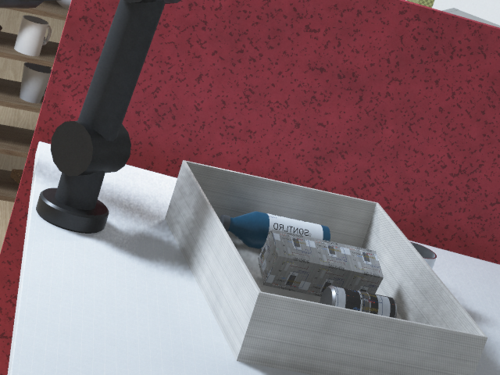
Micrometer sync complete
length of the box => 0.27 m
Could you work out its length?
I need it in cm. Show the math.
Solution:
True size: about 27.0 cm (given)
So the length is 27.0 cm.
